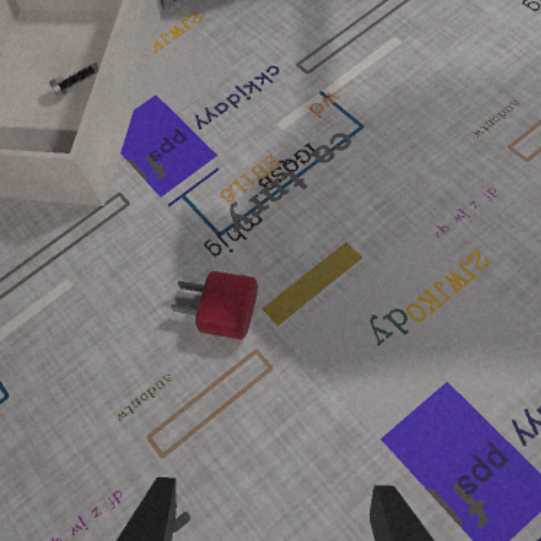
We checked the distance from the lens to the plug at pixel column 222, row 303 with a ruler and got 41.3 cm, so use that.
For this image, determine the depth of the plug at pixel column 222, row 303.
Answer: 41.3 cm
